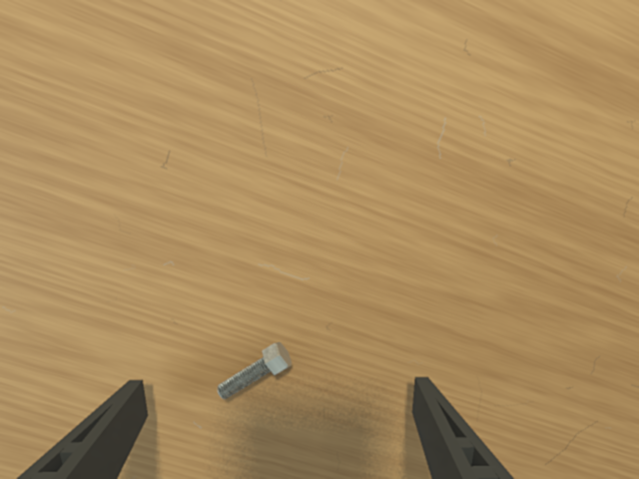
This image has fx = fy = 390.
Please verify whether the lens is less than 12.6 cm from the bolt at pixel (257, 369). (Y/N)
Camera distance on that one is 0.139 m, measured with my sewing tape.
N
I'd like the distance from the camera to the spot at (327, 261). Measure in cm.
13.6 cm
